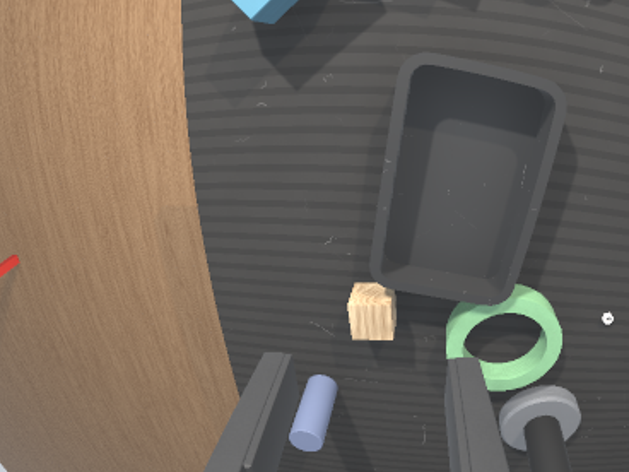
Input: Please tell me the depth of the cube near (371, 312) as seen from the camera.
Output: 0.324 metres.
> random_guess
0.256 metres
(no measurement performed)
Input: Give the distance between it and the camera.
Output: 0.324 metres.
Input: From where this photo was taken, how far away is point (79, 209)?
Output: 1.446 metres.
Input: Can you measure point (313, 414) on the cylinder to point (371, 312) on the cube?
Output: 0.122 metres.
